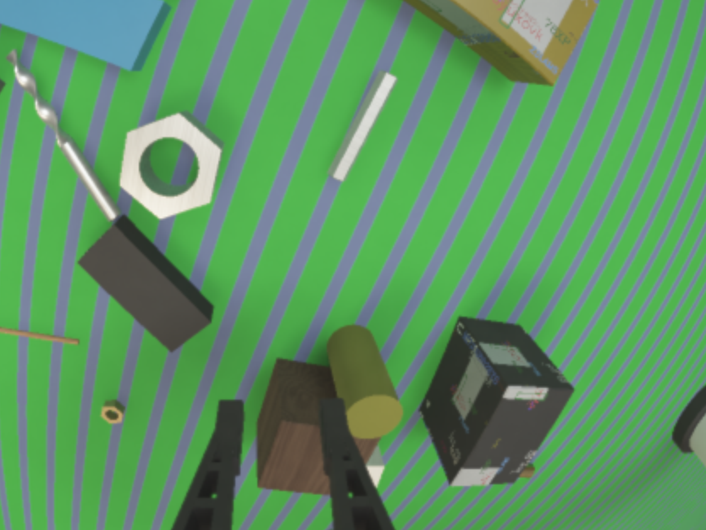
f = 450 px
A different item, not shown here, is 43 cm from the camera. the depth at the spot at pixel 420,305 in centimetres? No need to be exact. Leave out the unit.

24

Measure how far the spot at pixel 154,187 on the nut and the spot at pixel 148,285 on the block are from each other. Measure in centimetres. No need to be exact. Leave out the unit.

5

